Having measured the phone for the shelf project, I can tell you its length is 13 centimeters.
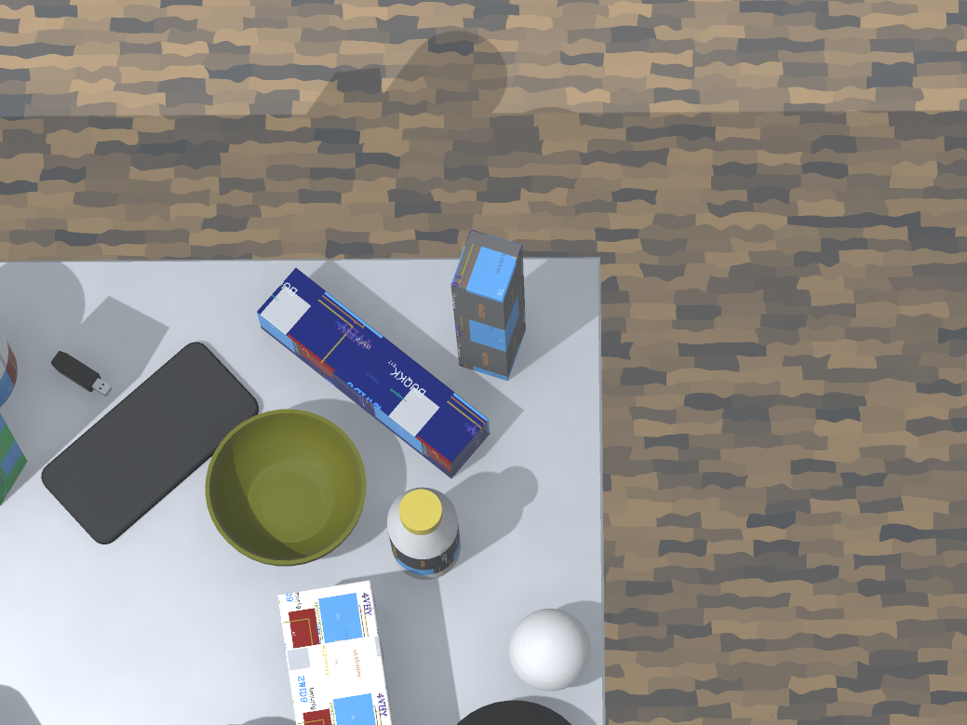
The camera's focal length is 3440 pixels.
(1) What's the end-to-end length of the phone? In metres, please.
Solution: 0.13 metres
